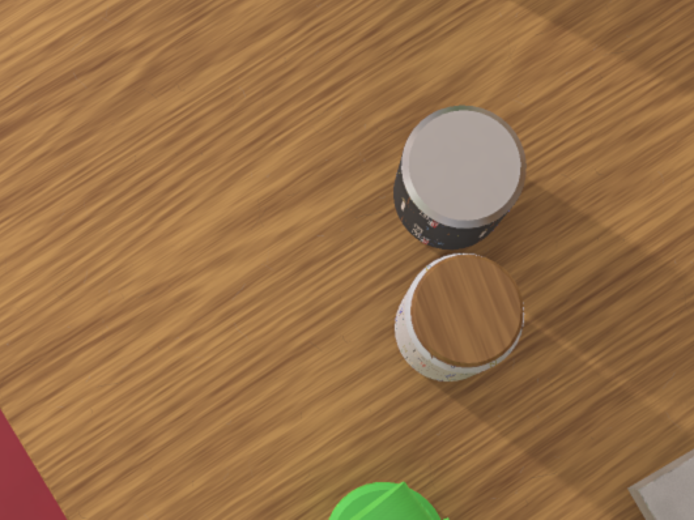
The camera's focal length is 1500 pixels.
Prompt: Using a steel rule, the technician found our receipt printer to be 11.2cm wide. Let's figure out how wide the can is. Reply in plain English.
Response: In reality, the can is 7.2cm wide.

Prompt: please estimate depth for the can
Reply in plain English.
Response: Relative to the camera, the can sits at a depth of 88.2cm.

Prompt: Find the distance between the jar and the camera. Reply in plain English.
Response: The z-distance from the camera to the jar is 83.1cm.

